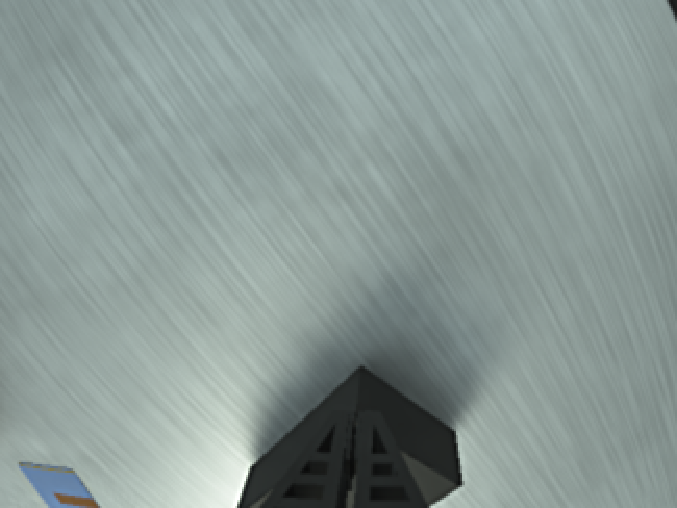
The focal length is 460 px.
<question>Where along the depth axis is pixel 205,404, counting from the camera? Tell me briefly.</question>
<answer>0.177m or so.</answer>
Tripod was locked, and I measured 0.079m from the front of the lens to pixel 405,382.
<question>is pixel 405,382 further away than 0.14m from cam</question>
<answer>no</answer>
